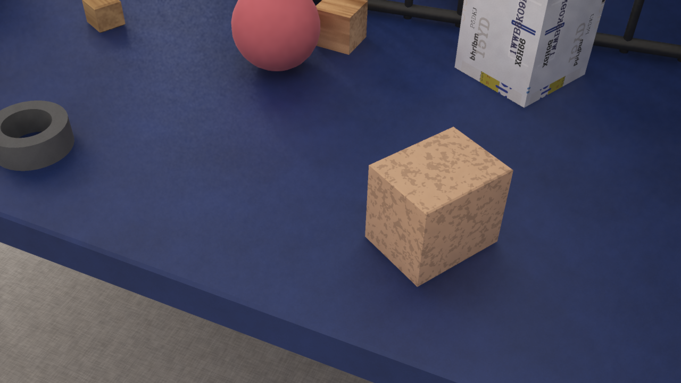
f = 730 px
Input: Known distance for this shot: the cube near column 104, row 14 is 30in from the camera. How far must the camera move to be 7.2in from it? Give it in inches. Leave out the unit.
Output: 22.8
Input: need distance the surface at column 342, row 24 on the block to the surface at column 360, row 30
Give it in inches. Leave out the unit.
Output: 1.3
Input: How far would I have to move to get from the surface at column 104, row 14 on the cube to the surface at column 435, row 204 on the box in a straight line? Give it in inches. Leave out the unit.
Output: 18.3
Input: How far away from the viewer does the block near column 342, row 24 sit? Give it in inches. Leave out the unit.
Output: 28.7
